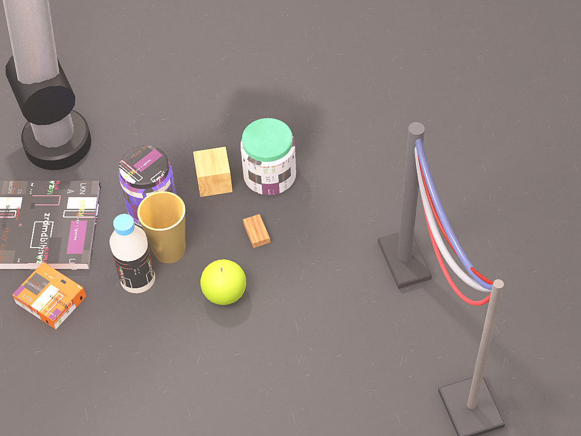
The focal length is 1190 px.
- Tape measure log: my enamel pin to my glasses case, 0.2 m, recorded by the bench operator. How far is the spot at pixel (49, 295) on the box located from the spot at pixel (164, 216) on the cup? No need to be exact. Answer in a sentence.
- The 3D distance between the spot at pixel (49, 295) on the box and the spot at pixel (164, 216) on the cup comes to 0.2 m.
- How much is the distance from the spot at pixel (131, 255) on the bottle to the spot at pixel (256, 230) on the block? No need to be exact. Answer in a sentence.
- Going straight from the spot at pixel (131, 255) on the bottle to the spot at pixel (256, 230) on the block covers 0.2 m.
